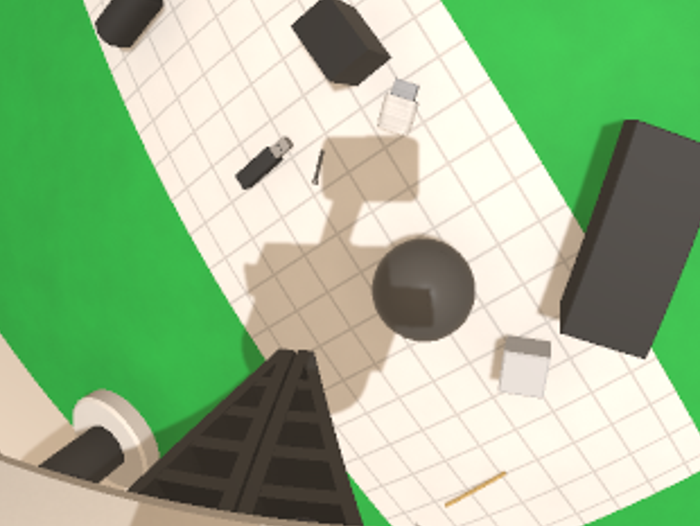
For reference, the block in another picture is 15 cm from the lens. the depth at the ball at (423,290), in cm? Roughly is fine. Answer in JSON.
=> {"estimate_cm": 28}
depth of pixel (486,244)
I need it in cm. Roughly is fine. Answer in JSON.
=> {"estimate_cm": 32}
